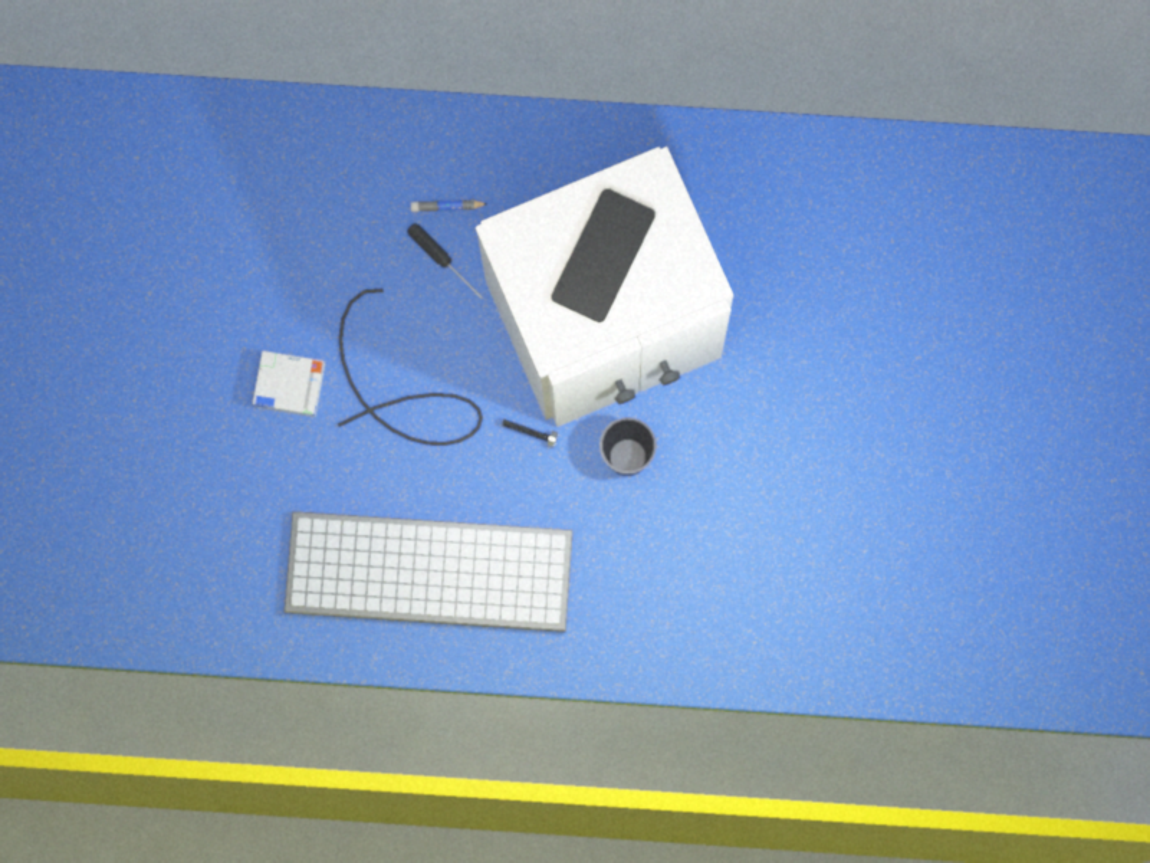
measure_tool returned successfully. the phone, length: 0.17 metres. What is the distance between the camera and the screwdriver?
4.41 metres.
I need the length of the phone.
0.17 metres.
